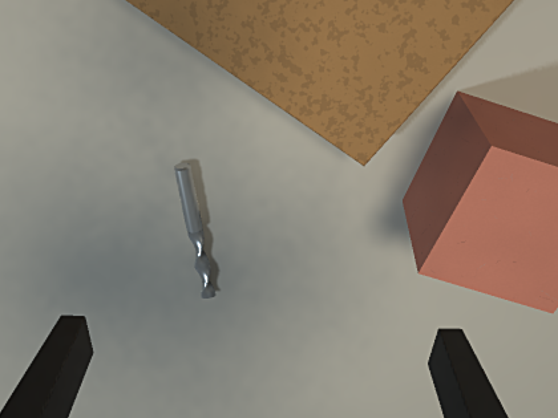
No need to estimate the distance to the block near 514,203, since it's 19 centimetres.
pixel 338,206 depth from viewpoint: 26.7 centimetres
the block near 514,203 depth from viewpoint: 19 centimetres
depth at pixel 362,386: 33.6 centimetres
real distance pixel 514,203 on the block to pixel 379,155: 7.5 centimetres
